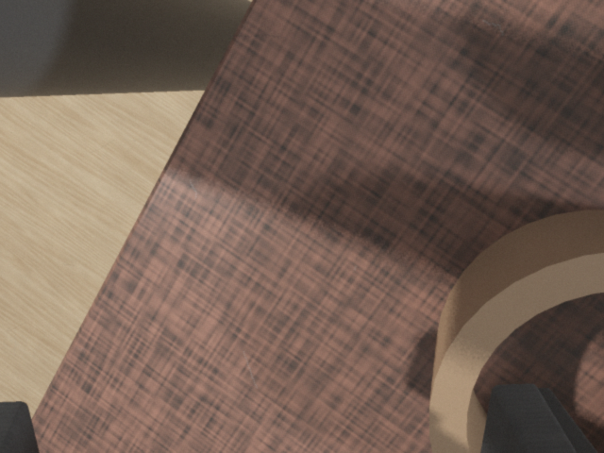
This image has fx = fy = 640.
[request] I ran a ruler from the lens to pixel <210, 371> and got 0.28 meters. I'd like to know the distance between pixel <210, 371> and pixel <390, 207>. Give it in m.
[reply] 0.109 meters
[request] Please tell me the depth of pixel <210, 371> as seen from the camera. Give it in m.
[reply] 0.28 meters
